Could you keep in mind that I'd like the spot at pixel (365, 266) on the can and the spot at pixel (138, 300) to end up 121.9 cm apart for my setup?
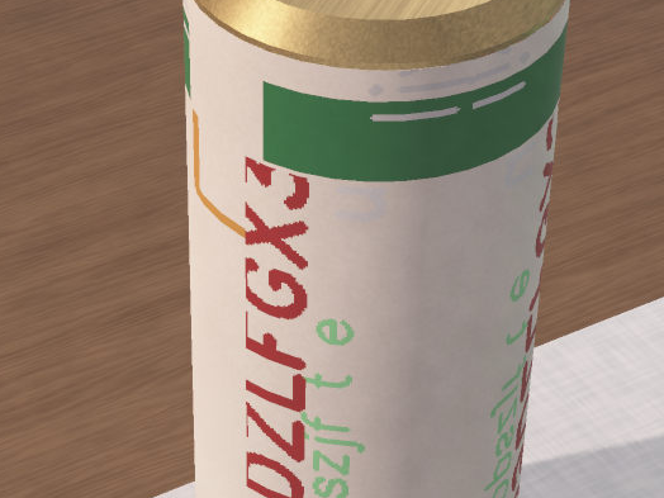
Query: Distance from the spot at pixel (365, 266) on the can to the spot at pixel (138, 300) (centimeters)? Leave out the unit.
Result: 159.6
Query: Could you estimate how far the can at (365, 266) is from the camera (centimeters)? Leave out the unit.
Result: 29.9
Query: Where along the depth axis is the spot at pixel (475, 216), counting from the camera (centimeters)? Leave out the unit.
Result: 29.9
